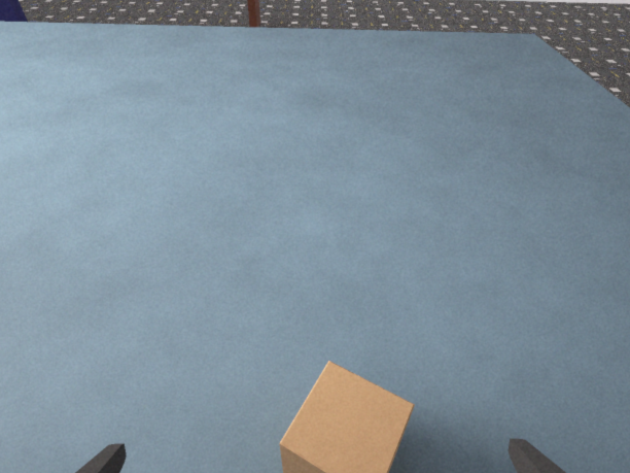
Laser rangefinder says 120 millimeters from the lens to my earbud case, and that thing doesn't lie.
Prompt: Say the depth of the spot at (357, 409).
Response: About 110 millimeters.

